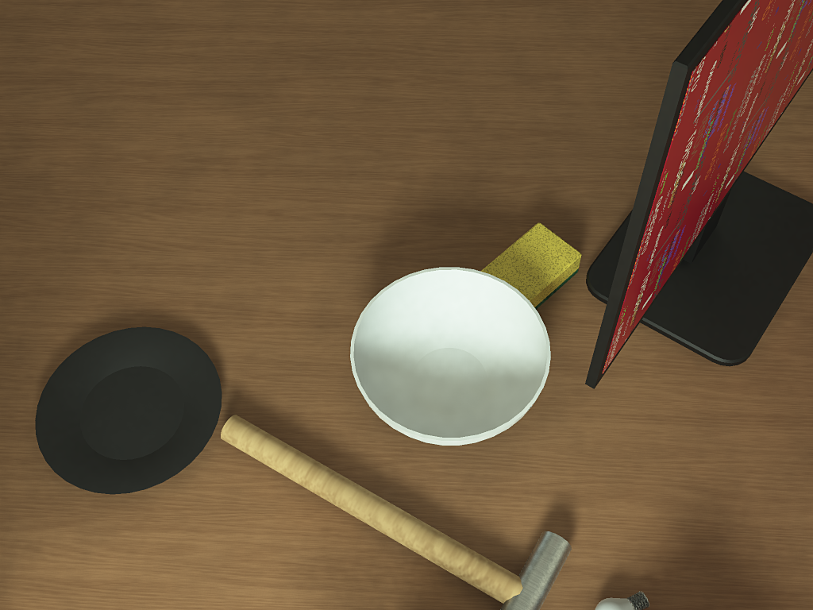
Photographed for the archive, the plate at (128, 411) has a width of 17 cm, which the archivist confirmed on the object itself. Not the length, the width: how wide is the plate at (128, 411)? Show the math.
True span = 17.0 cm, as given
No estimate is needed, so the answer is 17.0 cm.
